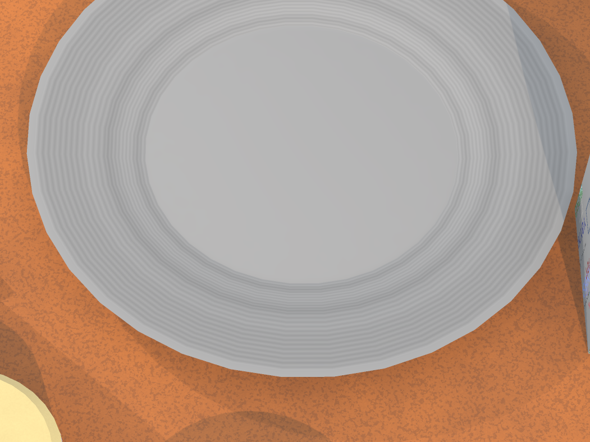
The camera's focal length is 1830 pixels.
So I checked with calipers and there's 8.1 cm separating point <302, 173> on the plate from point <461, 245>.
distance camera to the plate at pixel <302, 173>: 82.7 cm
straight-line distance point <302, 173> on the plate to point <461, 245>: 8.1 cm
